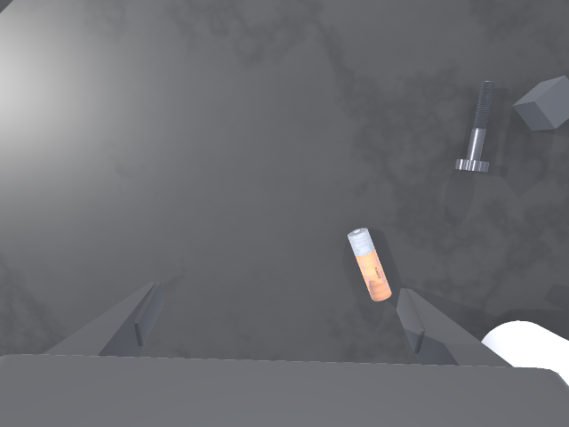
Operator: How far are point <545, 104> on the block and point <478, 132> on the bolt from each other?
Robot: ~38 mm.
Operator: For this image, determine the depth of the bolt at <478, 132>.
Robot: ~224 mm.
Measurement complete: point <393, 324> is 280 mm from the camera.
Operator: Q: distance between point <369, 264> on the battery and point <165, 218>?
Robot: ~156 mm.
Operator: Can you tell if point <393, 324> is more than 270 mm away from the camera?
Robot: Yep.
